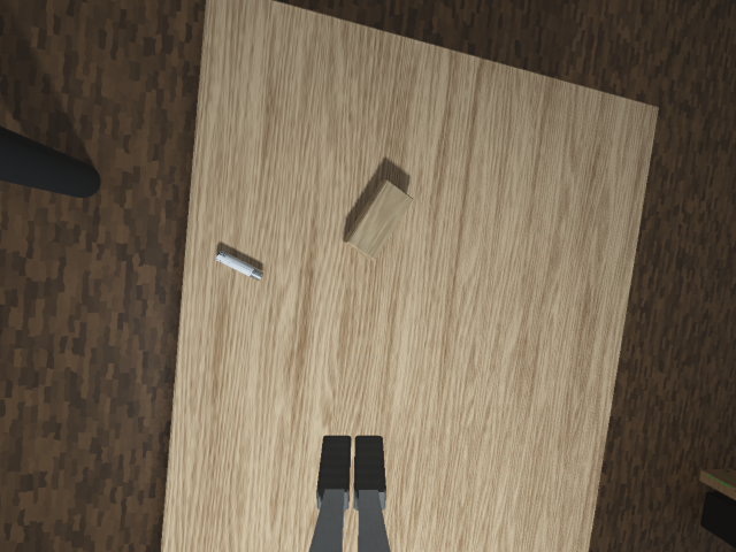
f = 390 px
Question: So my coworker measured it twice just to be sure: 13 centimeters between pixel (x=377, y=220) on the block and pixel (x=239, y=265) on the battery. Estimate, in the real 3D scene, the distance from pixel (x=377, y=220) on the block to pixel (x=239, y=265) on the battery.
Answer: 13 centimeters

